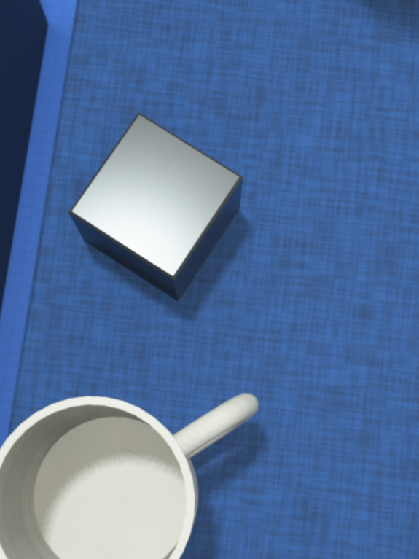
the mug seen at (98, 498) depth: 43.3cm
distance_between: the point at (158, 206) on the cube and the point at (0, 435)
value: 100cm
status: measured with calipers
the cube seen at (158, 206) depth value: 39.3cm
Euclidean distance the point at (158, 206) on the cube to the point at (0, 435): 100cm
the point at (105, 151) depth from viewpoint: 45.3cm
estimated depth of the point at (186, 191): 39.5cm
